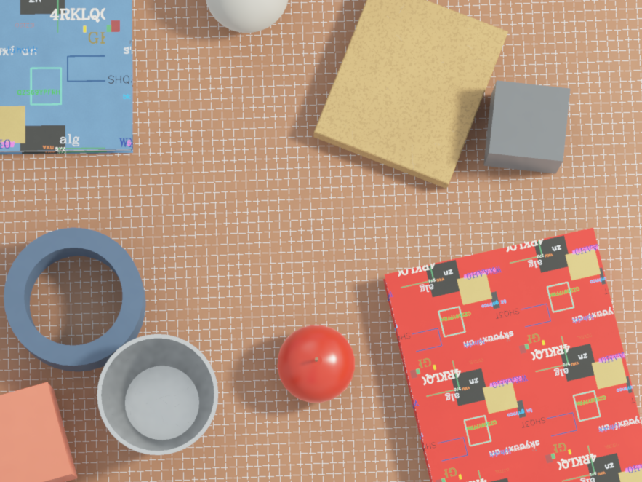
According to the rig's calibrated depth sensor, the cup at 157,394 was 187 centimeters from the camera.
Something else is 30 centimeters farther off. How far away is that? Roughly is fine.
It works out to 217 centimeters.
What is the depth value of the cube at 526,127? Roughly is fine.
The distance between the lens and the cube at 526,127 is 185 centimeters.
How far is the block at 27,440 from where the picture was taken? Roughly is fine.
Relative to the camera, the block at 27,440 sits at a depth of 182 centimeters.
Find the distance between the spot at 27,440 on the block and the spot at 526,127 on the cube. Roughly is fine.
The direct distance between the spot at 27,440 on the block and the spot at 526,127 on the cube works out to 39 centimeters.
